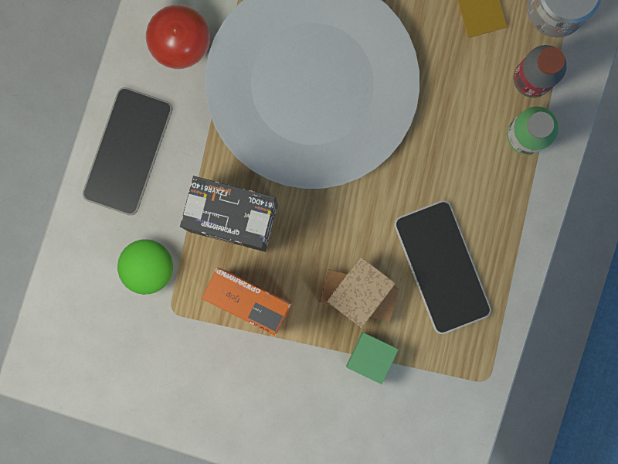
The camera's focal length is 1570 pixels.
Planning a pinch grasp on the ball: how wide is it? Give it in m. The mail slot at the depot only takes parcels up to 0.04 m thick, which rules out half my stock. approximately 0.07 m
